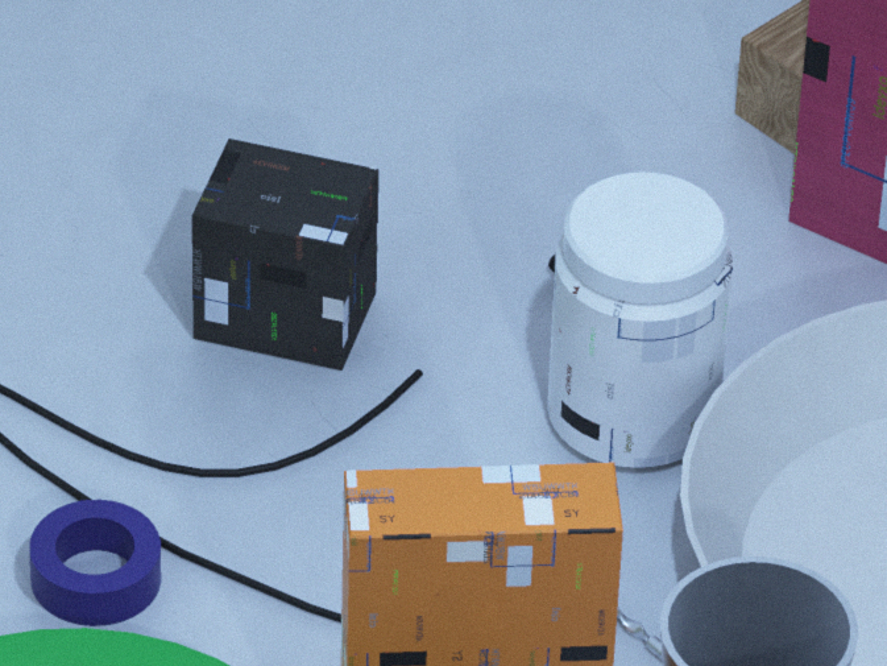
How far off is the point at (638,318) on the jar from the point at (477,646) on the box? 0.7 ft
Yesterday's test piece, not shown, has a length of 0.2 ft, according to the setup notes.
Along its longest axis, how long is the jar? 0.4 ft
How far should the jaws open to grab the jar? 0.2 ft
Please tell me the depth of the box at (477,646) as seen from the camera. 6.6 ft
